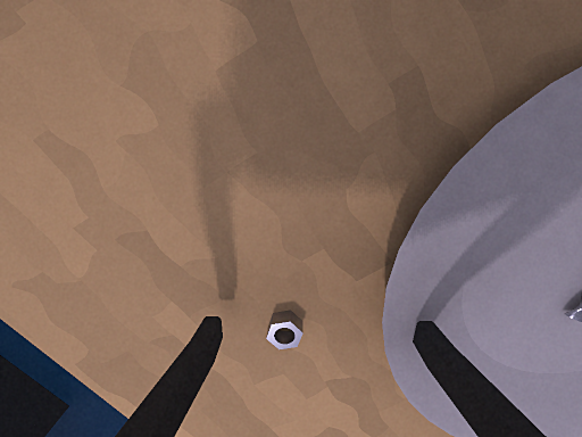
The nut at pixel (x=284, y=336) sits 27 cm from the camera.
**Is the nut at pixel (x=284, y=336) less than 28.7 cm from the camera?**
yes

